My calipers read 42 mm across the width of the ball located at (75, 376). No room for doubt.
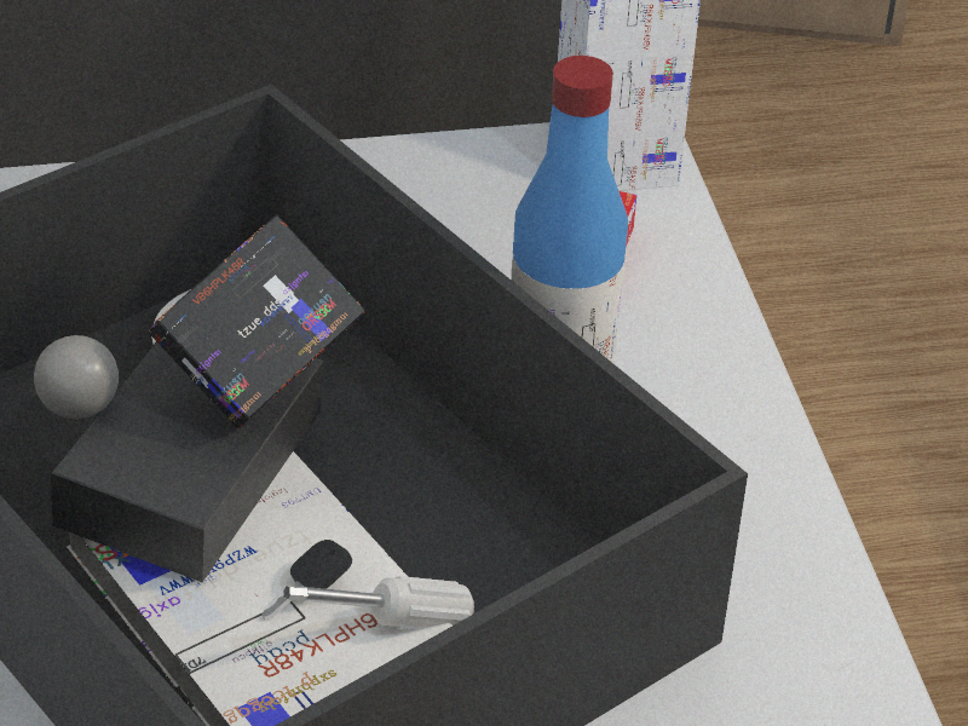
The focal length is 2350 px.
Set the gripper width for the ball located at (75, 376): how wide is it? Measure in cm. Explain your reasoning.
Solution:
Actual size = 4.2 cm (as stated)
So the width is 4.2 cm.
